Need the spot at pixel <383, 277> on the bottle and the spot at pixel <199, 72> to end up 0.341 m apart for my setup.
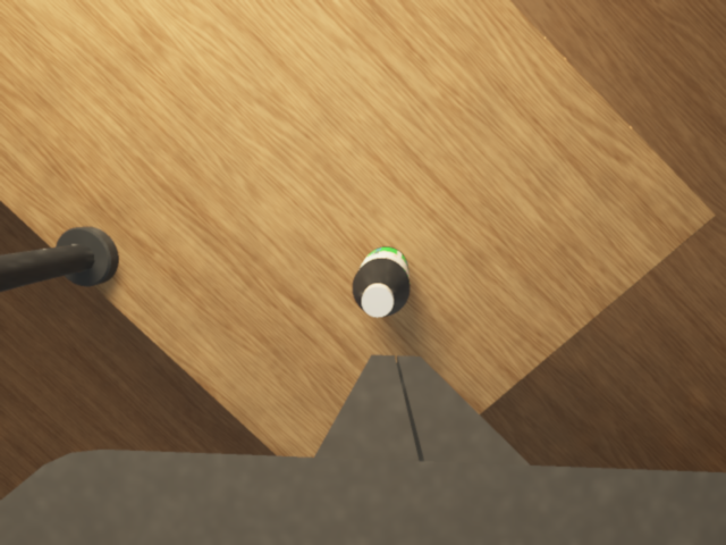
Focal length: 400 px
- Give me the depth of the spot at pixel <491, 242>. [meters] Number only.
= 0.551
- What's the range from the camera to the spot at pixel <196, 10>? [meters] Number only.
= 0.537
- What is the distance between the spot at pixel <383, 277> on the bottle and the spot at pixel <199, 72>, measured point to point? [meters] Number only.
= 0.401
